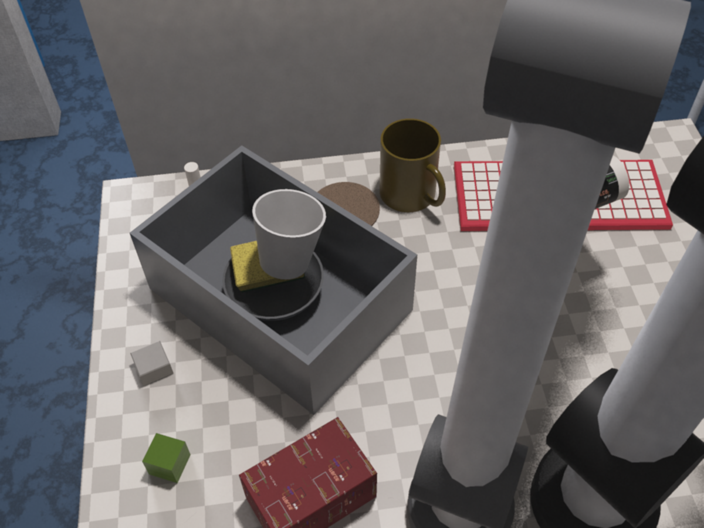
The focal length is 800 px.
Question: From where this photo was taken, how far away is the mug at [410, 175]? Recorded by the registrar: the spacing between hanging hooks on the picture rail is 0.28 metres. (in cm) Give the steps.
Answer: Physical size ≈ 8.2 cm
Edge pixels: (380, 165), (437, 165)
Size in pixels = 437 − 380 = 57 px
Distance from the camera = focal length × physical size ÷ size in pixels = 800 × 8.2 ÷ 57 = 115.1 cm
